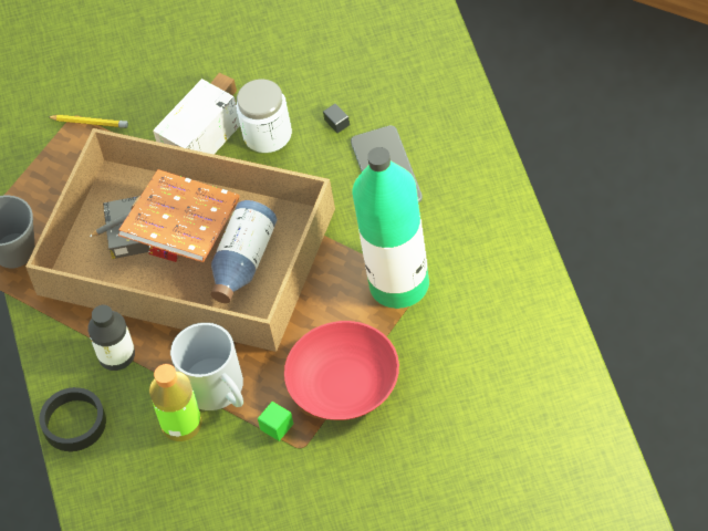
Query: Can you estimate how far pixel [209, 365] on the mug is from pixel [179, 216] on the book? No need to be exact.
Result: roughly 0.2 meters
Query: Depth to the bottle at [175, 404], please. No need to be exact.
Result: roughly 3.2 meters
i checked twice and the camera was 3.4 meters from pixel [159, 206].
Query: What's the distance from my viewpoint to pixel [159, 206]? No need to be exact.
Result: 3.4 meters
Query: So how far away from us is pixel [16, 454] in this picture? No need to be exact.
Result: roughly 4.3 meters
